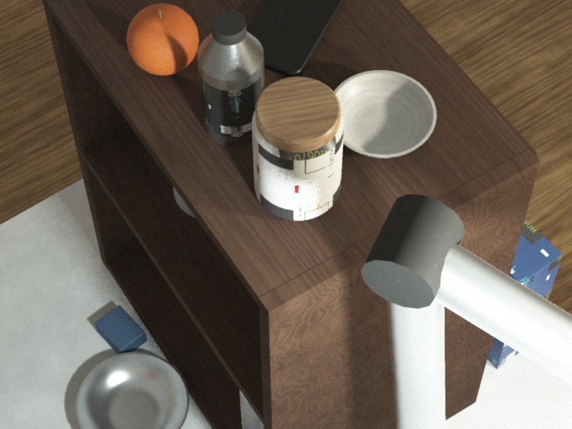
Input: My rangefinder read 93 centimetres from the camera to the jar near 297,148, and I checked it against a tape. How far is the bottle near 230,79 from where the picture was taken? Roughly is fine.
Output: The z-distance from the camera to the bottle near 230,79 is 98 centimetres.
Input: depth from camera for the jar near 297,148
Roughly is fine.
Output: The range from the camera to the jar near 297,148 is 93 centimetres.
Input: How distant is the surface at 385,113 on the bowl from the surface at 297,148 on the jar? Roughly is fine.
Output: Going straight from the surface at 297,148 on the jar to the surface at 385,113 on the bowl covers 15 centimetres.
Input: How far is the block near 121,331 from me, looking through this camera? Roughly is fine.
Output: The depth of the block near 121,331 is 142 centimetres.
